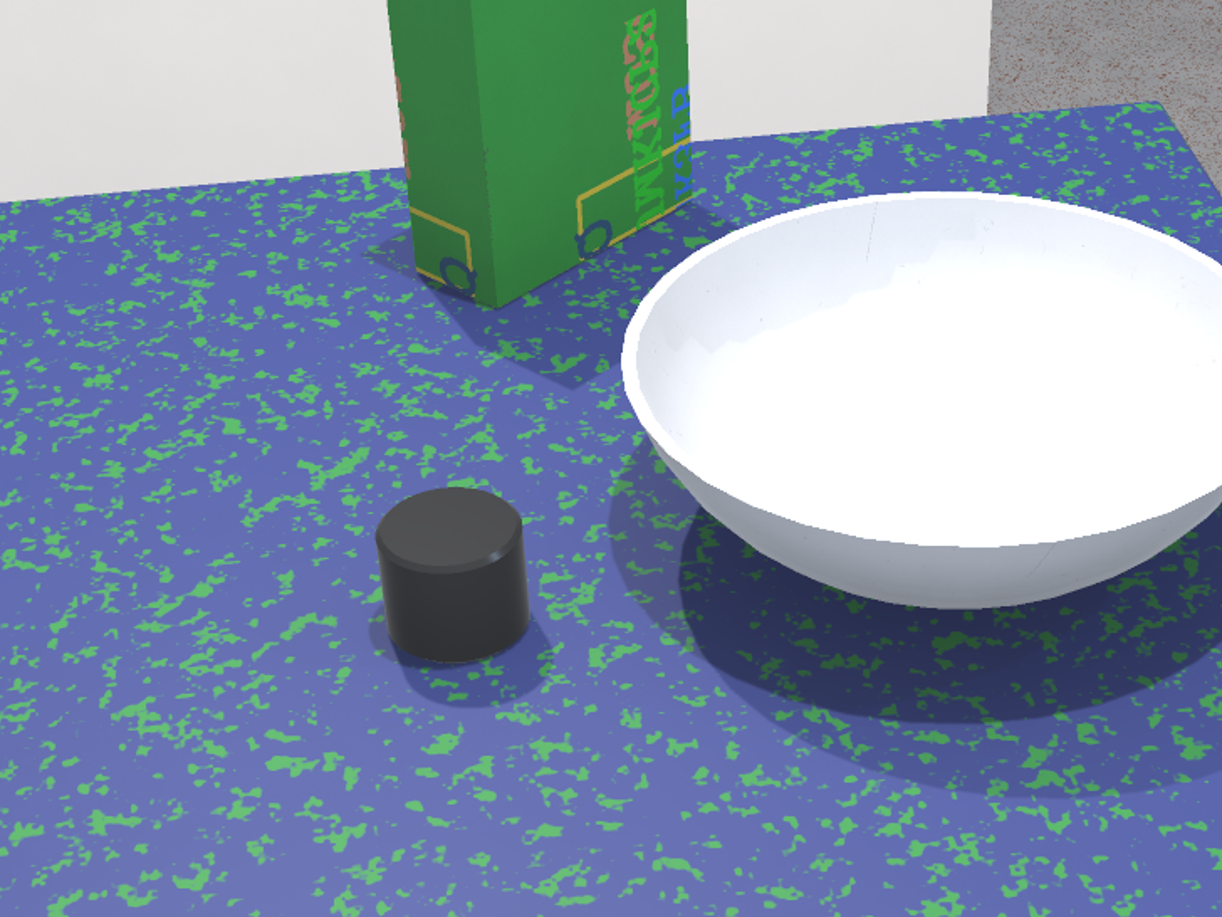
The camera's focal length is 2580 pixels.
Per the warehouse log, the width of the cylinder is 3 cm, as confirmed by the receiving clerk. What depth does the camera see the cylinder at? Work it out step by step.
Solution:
Real span ≈ 3.0 cm (your figure)
Endpoints: (381, 581), (526, 568)
Apparent span = √((526 - 381)² + (581 - 568)²) = 146 px
Distance from the camera = focal length · real span / apparent span = 2580 · 3.0 / 146 = 53.0 cm
